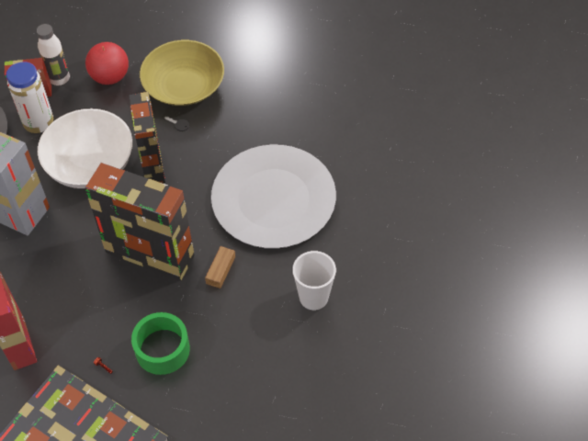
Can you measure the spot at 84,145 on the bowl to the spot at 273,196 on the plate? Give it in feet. 1.3 ft
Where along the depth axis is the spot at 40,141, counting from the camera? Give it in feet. 6.3 ft
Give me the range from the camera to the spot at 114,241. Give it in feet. 5.9 ft
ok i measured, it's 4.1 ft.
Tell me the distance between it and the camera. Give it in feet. 4.1 ft
